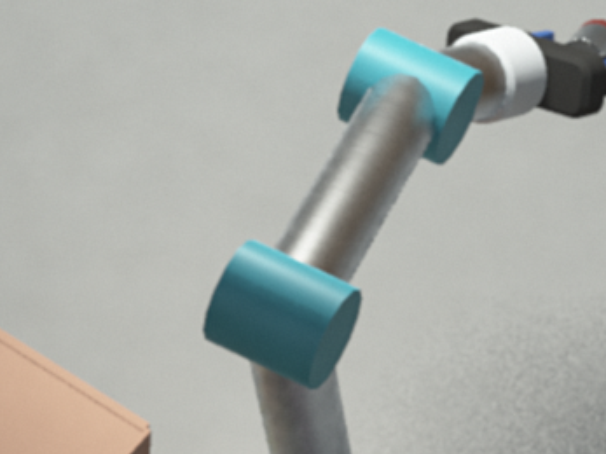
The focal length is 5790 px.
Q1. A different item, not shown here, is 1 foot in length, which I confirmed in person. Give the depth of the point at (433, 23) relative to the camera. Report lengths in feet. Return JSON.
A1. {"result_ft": 14.3}

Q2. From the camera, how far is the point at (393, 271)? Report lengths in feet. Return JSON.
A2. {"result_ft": 13.9}

